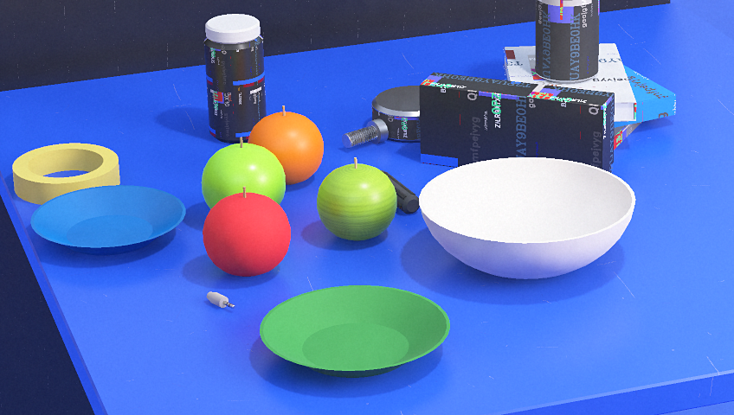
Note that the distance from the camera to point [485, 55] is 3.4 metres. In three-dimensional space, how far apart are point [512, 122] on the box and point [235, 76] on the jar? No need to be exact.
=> 0.4 metres
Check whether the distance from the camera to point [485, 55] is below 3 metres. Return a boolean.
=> false
